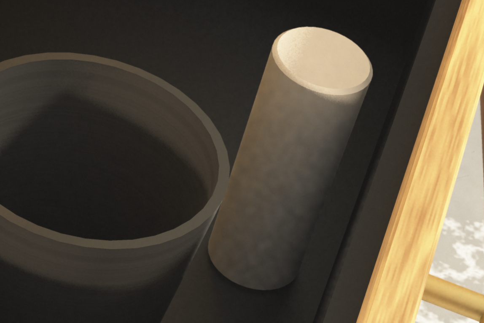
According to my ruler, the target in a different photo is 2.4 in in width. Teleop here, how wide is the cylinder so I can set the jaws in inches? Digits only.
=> 1.2
